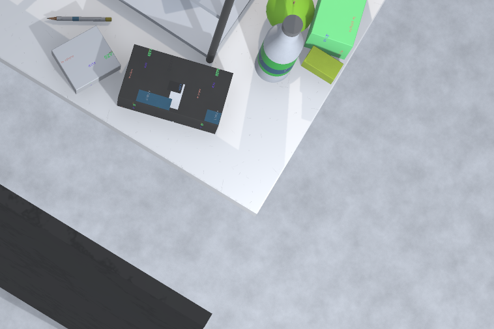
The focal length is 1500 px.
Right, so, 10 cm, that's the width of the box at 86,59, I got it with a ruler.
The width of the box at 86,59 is 10 cm.
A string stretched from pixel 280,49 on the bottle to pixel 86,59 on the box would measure 38 cm.
